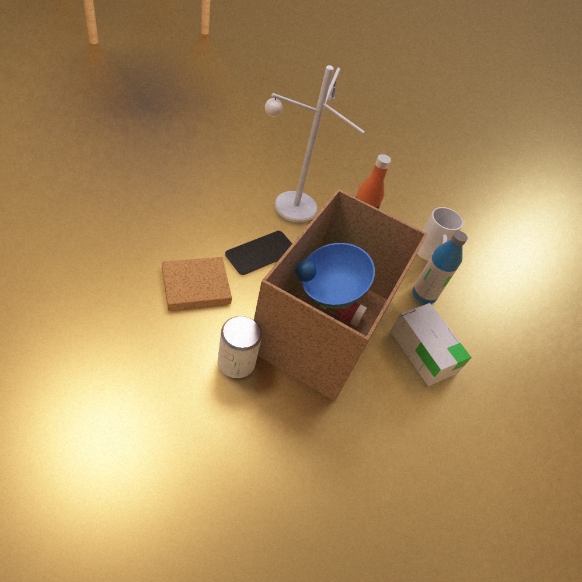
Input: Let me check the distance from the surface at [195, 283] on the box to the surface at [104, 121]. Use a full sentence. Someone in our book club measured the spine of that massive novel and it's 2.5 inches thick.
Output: Between the surface at [195, 283] on the box and the surface at [104, 121], the distance is 24.6 inches.
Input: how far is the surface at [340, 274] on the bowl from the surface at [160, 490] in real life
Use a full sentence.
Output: The segment joining the surface at [340, 274] on the bowl and the surface at [160, 490] has a length of 20.1 inches.
